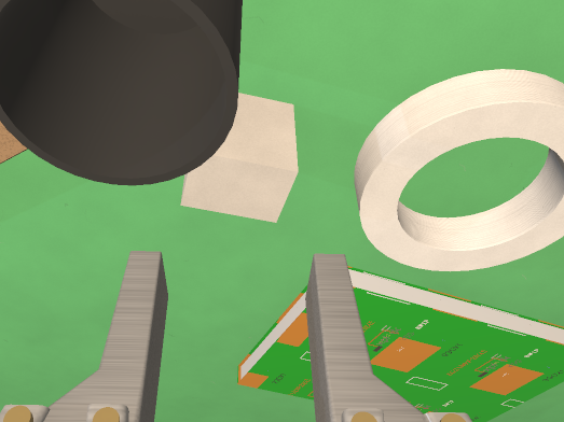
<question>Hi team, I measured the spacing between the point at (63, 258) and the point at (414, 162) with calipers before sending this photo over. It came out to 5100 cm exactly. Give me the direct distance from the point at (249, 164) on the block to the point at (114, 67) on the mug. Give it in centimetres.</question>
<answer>6.3 cm</answer>
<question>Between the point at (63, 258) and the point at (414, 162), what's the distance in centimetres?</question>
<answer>It looks closer to 21.9 cm, so I'd double-check that 5100 cm.</answer>
